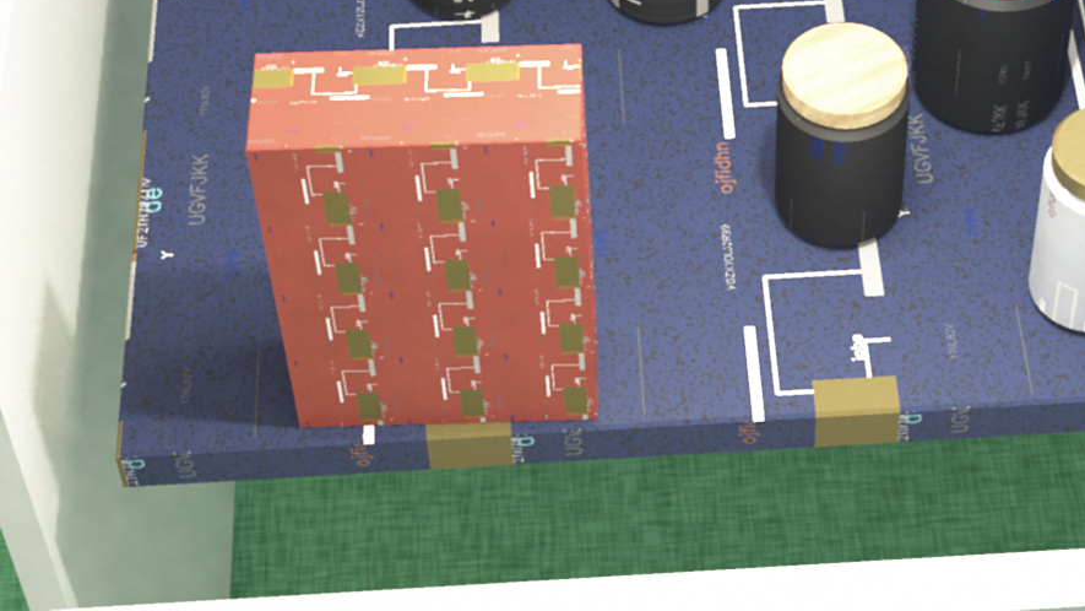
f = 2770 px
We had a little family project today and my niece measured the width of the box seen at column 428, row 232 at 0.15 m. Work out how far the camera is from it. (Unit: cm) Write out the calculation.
True span ≈ 15.0 cm (your figure)
Endpoints: (264, 241), (590, 231)
Apparent span = √((590 − 264)² + (241 − 231)²) = 326 px
Depth = focal length × true span ÷ apparent span = 2770 × 15.0 ÷ 326 = 127.5 cm
